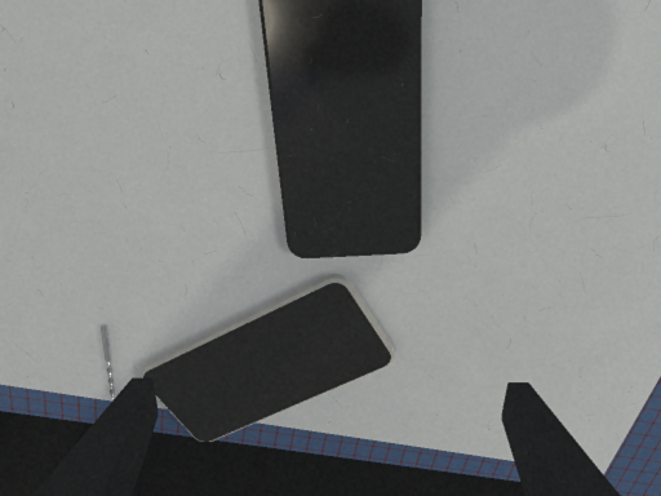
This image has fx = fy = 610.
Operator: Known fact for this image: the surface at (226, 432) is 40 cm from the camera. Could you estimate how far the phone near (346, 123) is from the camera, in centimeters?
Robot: That's 30 cm.
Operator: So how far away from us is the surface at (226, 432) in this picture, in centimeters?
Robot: That's 40 cm.
